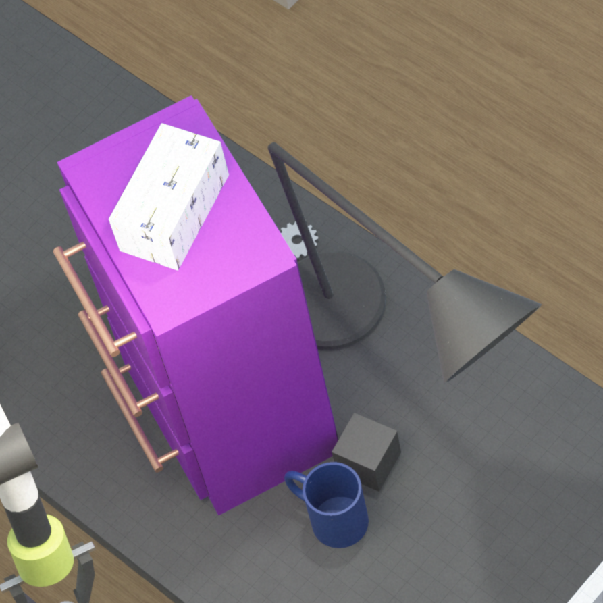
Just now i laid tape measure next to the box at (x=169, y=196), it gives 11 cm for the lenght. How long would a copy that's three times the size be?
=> 33 cm
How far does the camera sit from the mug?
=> Roughly 229 cm
